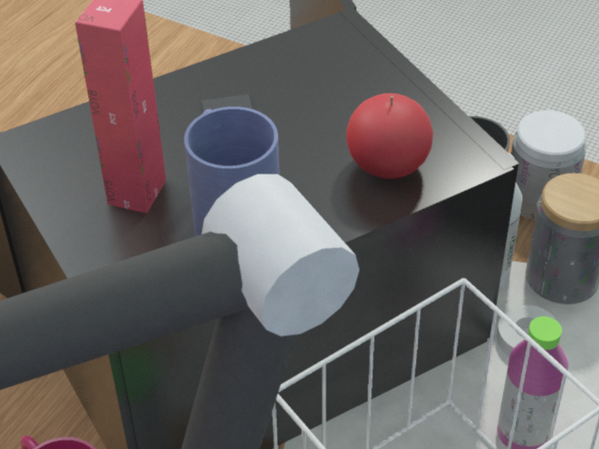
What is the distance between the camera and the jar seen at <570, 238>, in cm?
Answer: about 126.7 cm
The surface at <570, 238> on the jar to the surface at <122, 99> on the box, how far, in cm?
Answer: about 53.3 cm
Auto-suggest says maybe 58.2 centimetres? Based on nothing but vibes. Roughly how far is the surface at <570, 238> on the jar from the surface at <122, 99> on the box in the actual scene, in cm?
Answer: about 53.3 cm
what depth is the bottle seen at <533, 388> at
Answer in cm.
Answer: about 113.1 cm
